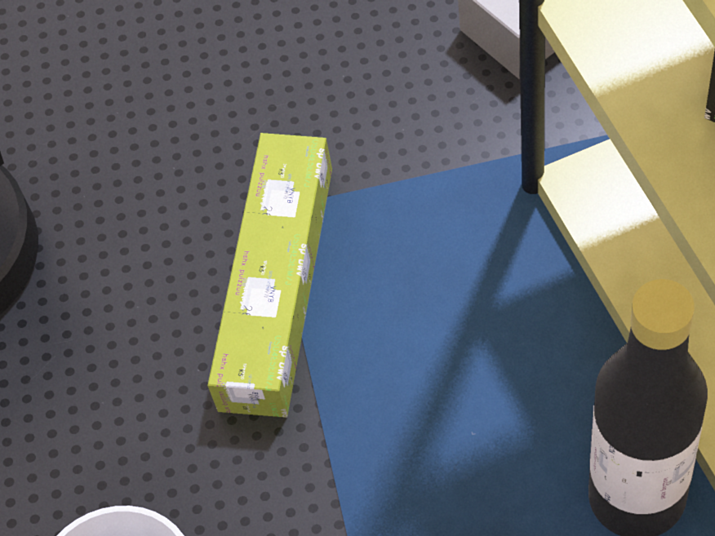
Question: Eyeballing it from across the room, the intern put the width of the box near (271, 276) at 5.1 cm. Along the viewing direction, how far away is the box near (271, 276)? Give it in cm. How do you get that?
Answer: Physical span ≈ 4.9 cm
Endpoints: (233, 267), (311, 282)
Apparent span = √((311 − 233)² + (282 − 267)²) = 79 px
Focal length ≈ 1630 px
Distance from the camera = focal length × physical span / apparent span = 1630 × 4.9 / 79 = 101.1 cm
